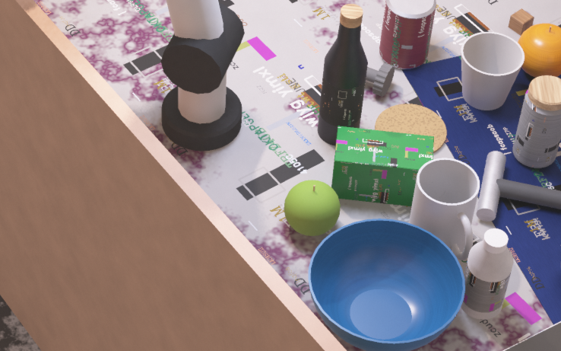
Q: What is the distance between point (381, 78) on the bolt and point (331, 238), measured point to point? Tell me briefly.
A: That's roughly 1.1ft.
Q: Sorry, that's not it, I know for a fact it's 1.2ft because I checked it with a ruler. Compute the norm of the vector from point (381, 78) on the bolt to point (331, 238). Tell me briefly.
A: It comes to 1.2ft.
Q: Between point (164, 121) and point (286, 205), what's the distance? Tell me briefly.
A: It comes to 0.8ft.
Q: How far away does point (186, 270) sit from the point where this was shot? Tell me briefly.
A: That's 6.7ft.
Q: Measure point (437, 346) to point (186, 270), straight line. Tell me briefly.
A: Straight line: 1.2ft.
